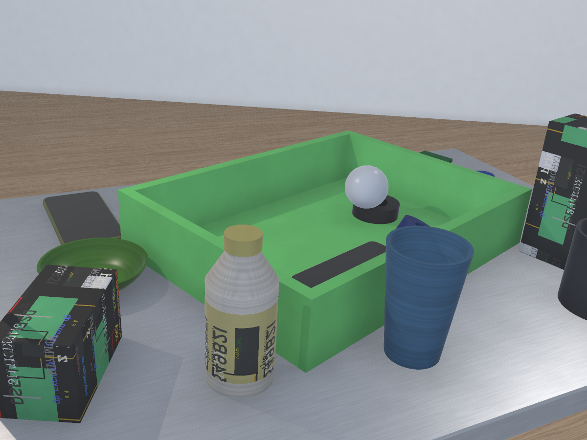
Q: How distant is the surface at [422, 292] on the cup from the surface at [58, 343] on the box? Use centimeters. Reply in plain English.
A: About 28 centimetres apart.
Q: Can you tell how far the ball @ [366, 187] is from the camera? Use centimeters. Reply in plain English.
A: Close to 79 centimetres.
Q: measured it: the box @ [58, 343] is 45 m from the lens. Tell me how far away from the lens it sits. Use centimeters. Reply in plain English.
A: Roughly 45 centimetres. The 45 m figure must have the wrong number or unit.
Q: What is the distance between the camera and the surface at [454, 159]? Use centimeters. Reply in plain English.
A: I'd say 111 centimetres.
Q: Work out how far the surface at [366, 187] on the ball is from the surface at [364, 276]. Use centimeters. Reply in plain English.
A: 25 centimetres
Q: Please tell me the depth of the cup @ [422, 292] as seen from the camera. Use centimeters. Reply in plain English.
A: It's about 52 centimetres away.
